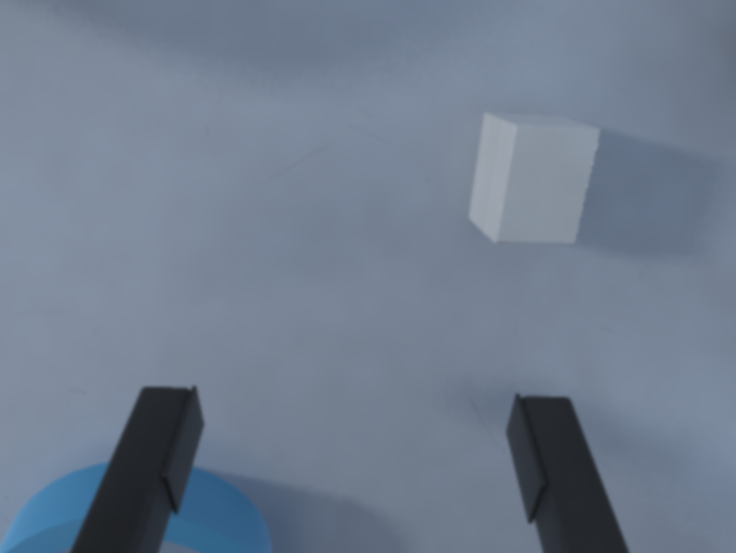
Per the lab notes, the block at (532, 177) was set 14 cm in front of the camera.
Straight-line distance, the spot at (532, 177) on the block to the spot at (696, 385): 12 cm.
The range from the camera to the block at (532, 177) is 14 cm.
